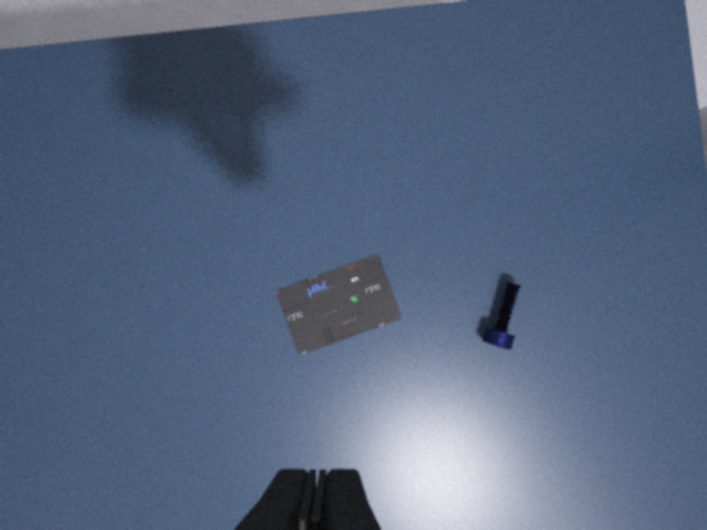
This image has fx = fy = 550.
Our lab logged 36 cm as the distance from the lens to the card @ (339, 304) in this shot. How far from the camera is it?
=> 36 cm
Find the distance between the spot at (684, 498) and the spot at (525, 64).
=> about 30.4 cm
